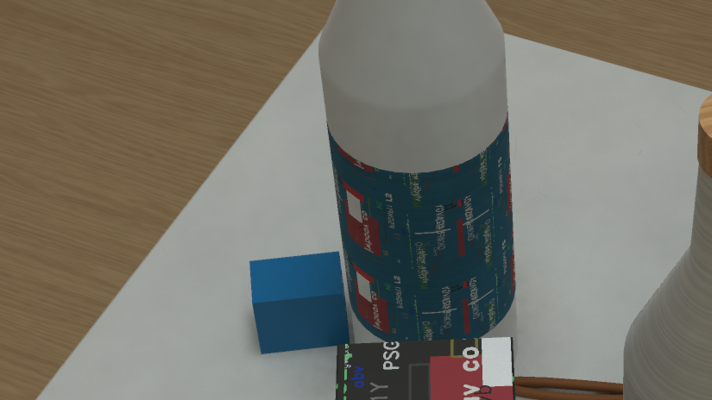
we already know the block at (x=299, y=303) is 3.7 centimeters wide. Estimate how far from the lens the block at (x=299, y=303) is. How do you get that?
Physical size = 3.7 cm (your figure)
Edges: (252, 308), (344, 297)
Size in the image = sqrt((344 - 252)**2 + (308 - 297)**2) = 93 px
Focal length ~ 2200 px
Depth = focal length * physical size / size in the image = 2200 * 3.7 / 93 = 87.5 cm
